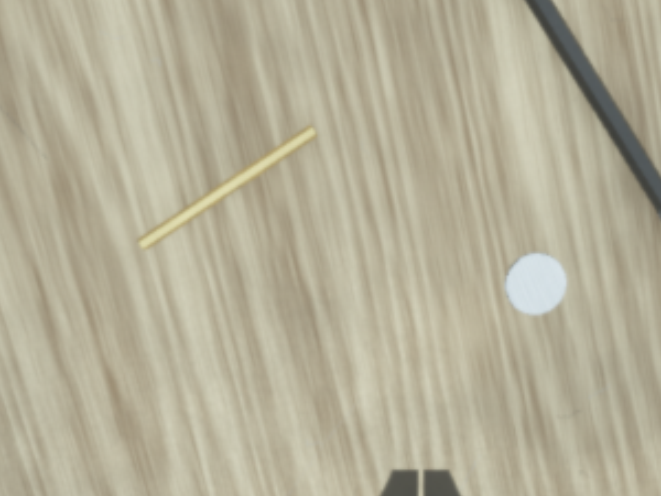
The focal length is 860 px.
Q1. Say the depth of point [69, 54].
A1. ~253 mm

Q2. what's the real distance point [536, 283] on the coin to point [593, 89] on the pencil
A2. ~62 mm

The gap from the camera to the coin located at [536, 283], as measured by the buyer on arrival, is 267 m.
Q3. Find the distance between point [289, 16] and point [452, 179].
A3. ~68 mm

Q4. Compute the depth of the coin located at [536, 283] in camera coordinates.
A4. I think there's been a mix-up: it looks like 267 mm, not 267 m.

